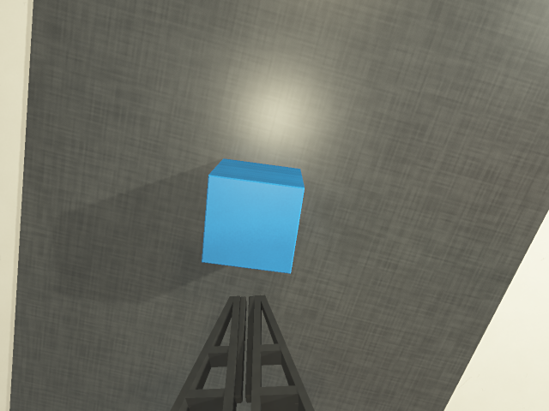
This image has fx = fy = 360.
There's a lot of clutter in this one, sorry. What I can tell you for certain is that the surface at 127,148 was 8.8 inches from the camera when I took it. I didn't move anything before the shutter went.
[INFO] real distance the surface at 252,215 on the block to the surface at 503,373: 9.2 inches.
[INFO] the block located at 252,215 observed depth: 7.2 inches.
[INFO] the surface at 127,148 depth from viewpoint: 8.8 inches.
